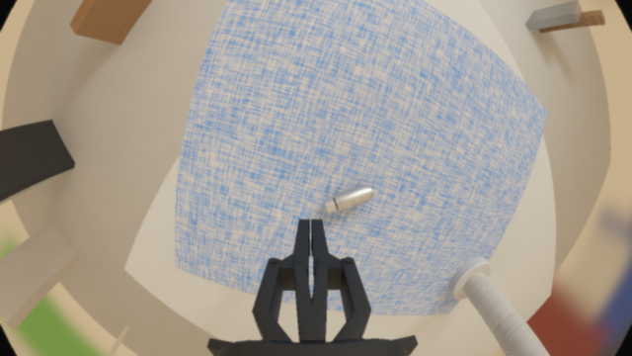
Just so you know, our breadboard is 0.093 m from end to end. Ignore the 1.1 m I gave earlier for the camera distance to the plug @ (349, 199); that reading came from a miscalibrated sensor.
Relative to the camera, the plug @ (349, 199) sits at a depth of 0.22 m.
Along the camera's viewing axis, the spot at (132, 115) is 0.936 m out.
